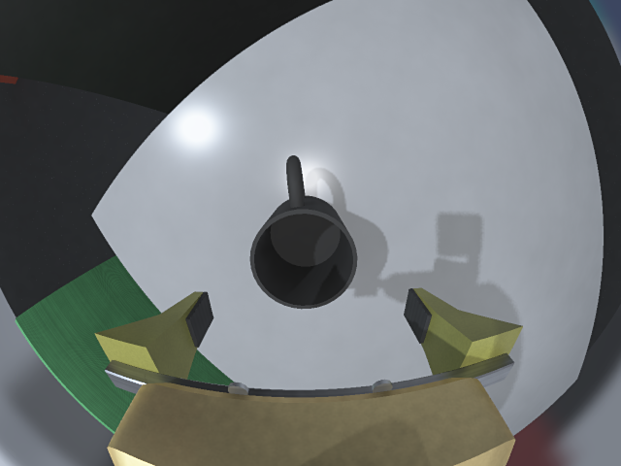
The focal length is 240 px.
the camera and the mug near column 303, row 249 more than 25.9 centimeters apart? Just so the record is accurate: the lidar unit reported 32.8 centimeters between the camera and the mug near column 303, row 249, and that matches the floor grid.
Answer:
Yes
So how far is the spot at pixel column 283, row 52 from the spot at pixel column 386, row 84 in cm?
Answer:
14.5
